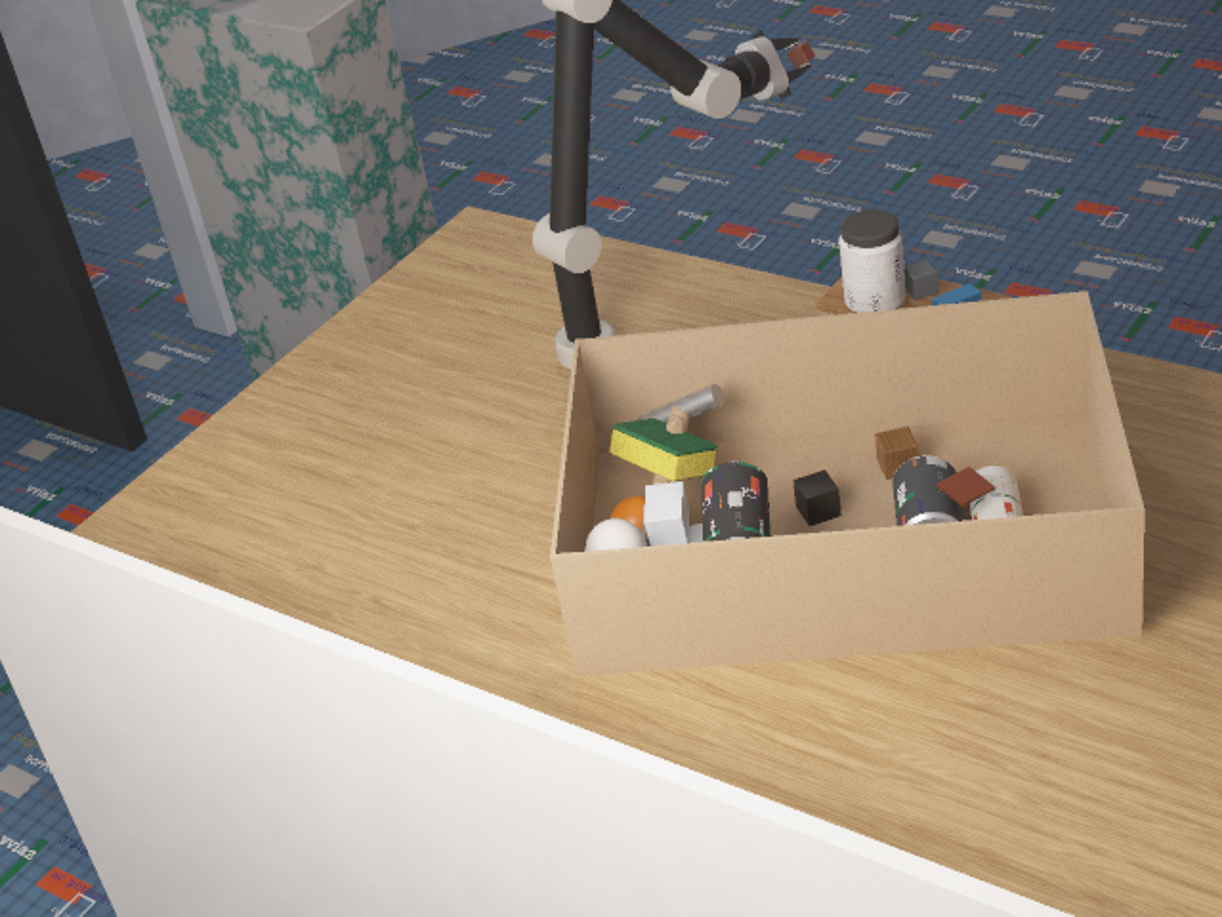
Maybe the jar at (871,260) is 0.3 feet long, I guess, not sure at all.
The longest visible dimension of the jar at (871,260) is 0.4 feet.
